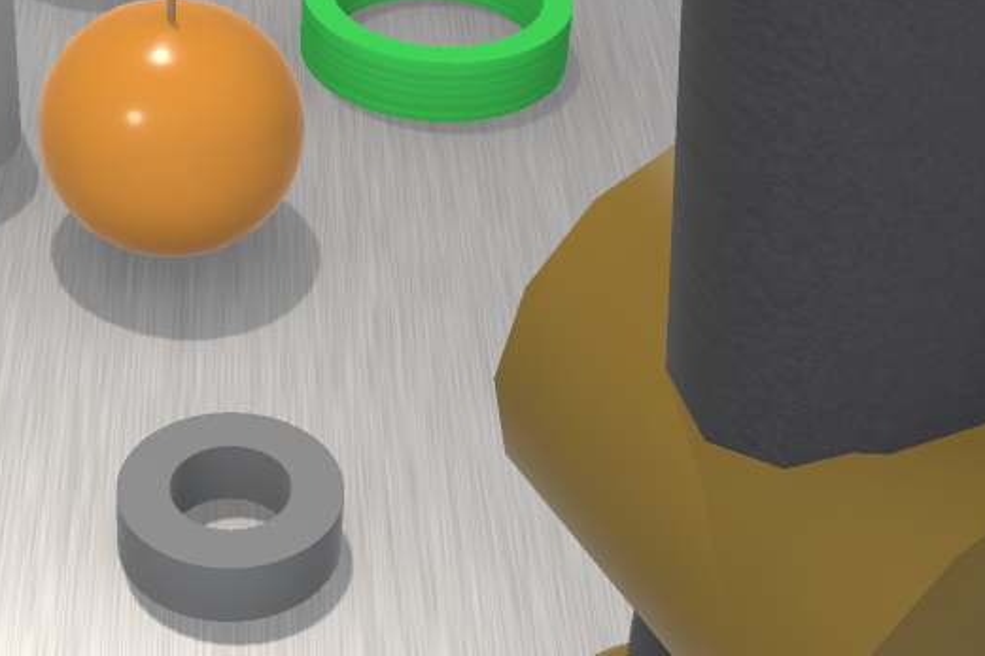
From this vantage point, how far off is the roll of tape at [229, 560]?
about 54.2 cm
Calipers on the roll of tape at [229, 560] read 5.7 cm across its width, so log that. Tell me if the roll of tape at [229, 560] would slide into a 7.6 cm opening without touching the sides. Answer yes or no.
yes
